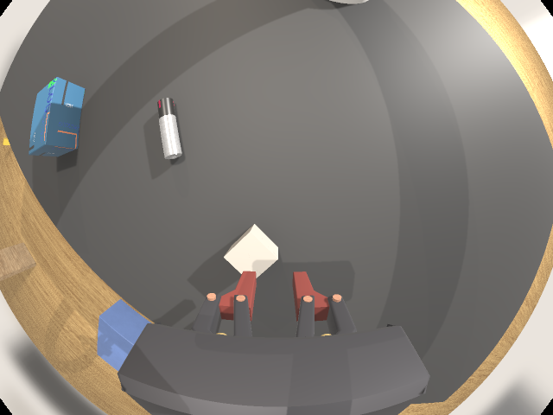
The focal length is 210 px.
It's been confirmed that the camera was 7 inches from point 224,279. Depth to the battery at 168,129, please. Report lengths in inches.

6 inches.

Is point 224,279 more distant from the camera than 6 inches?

Yes.

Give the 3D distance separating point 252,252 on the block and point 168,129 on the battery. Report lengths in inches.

5 inches.

